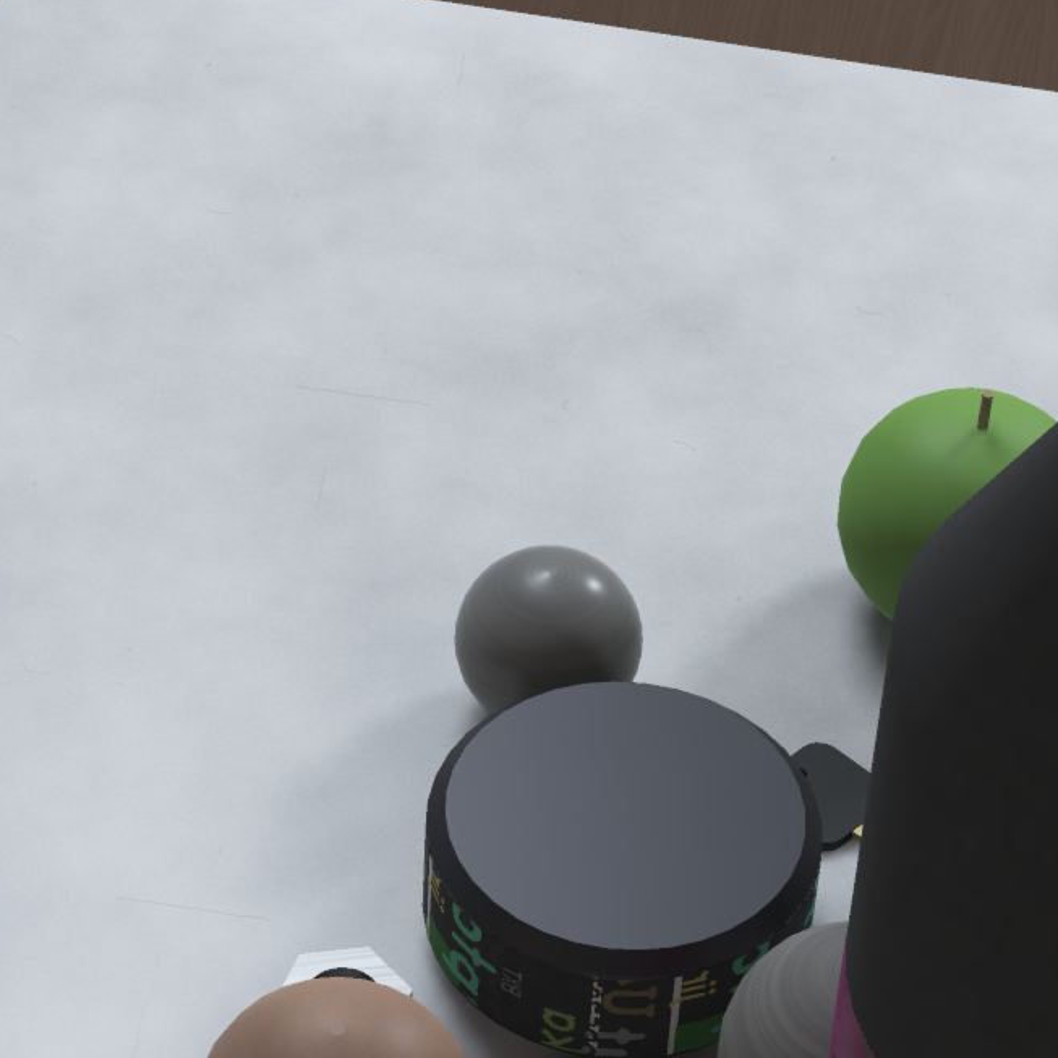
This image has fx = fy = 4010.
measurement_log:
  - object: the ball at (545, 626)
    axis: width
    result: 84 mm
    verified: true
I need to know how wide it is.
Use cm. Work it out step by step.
Actual span = 8.4 cm (given)
So the width is 8.4 cm.
